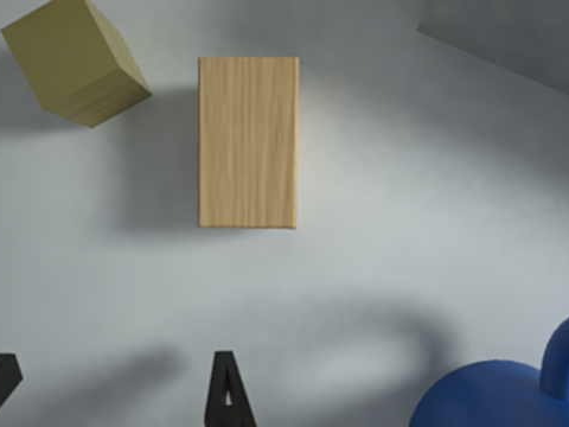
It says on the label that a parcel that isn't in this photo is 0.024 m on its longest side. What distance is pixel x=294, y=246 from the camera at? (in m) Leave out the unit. 0.129
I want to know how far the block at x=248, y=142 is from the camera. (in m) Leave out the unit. 0.102
